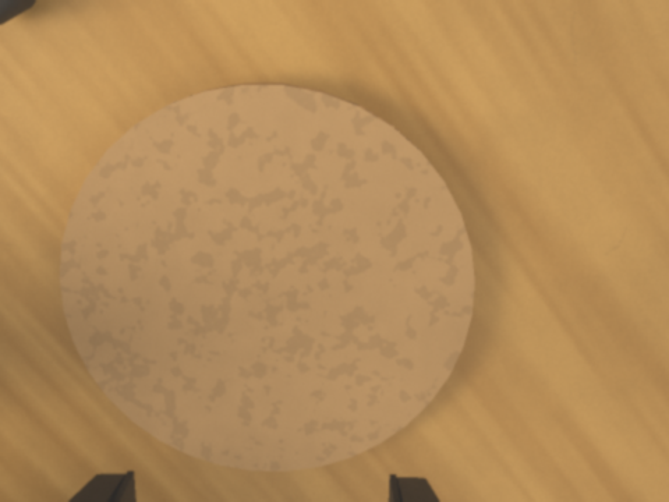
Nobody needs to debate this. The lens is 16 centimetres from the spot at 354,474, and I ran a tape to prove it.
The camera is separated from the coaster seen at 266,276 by 14 centimetres.
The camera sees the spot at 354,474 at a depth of 16 centimetres.
